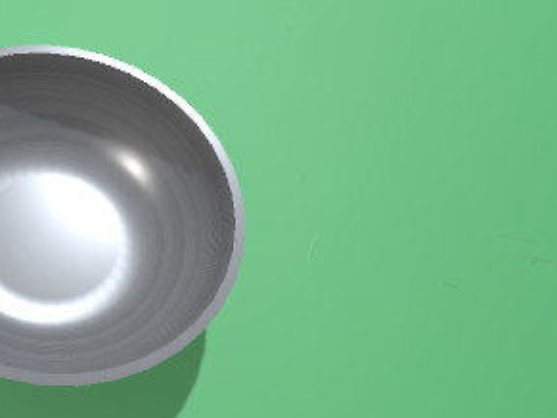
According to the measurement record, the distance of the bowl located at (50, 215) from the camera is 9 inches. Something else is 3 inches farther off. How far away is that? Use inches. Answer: It works out to 12 inches.
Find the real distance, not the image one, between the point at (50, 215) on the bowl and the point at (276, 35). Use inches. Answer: The Euclidean distance from the point at (50, 215) on the bowl to the point at (276, 35) measures 5 inches.
